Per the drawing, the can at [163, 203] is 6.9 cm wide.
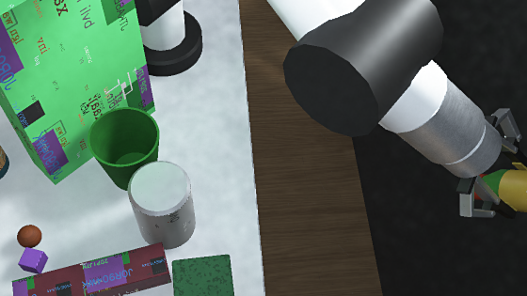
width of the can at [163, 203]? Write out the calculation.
True size = 6.9 cm (from the question)
No estimate is needed, so the answer is 6.9 cm.
